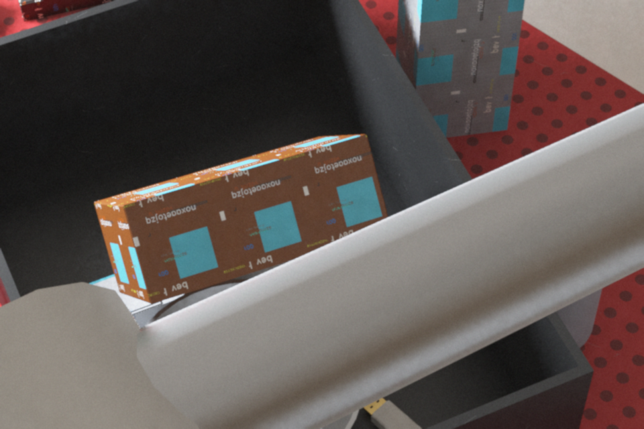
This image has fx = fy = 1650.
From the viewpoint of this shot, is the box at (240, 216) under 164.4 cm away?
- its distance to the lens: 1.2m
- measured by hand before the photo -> yes
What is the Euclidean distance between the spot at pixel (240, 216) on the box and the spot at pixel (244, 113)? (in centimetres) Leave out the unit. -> 29.2
